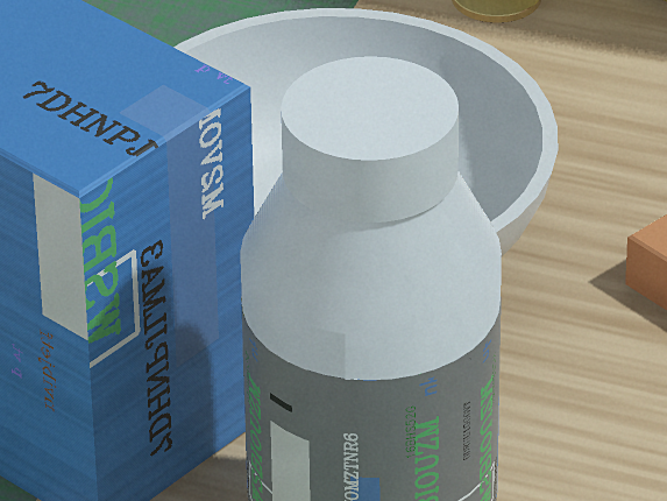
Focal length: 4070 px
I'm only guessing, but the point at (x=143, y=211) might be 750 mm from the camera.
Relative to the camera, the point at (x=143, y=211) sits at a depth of 721 mm.
